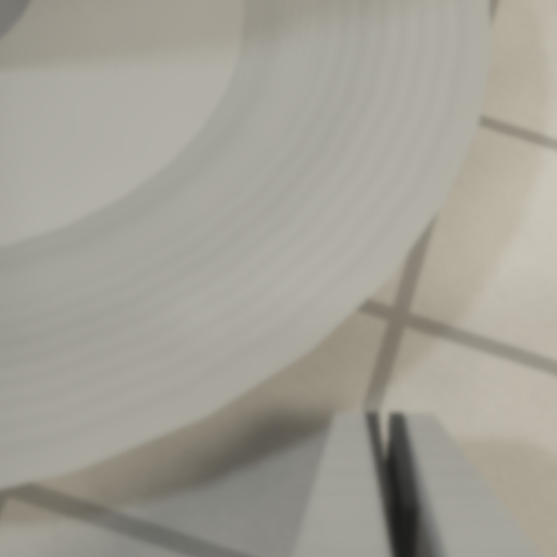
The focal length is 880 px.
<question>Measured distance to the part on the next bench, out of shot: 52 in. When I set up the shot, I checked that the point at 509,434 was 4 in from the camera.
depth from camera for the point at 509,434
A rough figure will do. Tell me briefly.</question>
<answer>Using the given value, 4 in.</answer>
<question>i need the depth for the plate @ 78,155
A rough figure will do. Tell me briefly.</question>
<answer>4 in from the camera.</answer>
